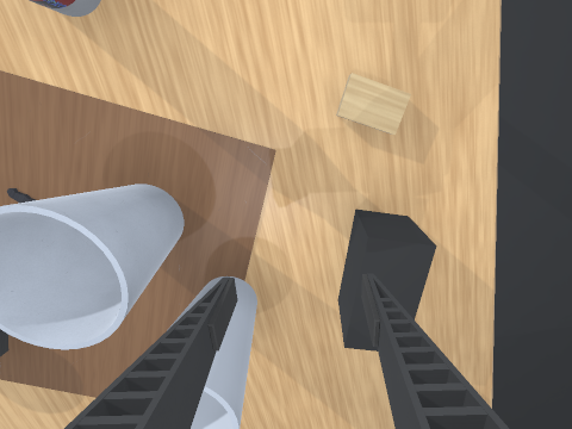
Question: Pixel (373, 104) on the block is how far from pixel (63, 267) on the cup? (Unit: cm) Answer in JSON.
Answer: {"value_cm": 21.2}

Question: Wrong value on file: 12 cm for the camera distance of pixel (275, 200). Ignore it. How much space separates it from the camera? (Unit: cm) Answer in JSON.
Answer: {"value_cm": 21.8}

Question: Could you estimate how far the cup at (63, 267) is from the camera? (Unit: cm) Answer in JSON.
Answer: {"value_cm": 19.1}

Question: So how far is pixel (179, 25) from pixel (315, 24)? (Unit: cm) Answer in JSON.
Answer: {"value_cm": 8.3}

